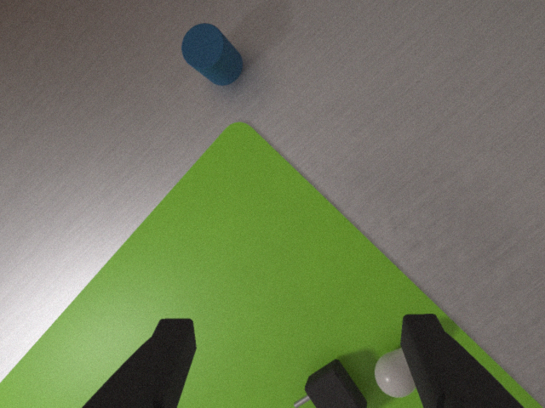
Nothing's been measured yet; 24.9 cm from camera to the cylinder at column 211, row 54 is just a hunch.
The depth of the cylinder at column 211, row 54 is 28.2 cm.
